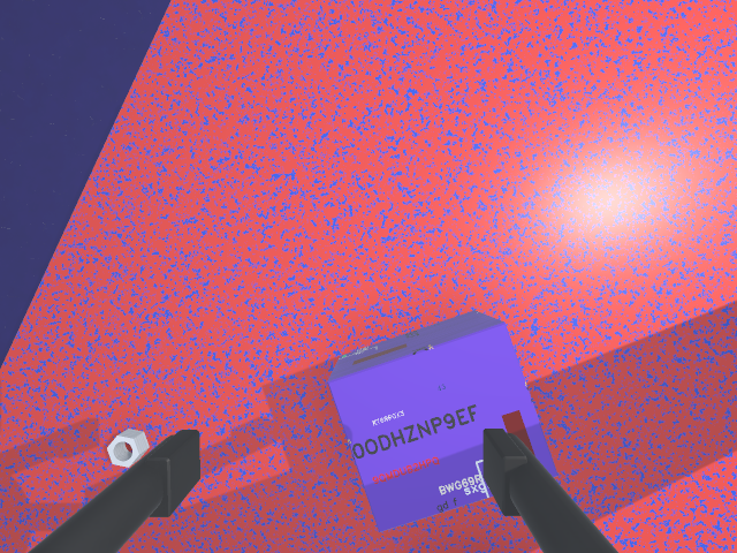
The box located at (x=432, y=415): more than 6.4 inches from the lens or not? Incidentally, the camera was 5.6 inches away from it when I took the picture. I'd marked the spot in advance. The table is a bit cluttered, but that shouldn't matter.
nope
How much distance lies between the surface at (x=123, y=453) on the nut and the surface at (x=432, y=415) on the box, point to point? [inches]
6.9
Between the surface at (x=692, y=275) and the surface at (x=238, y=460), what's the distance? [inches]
10.5
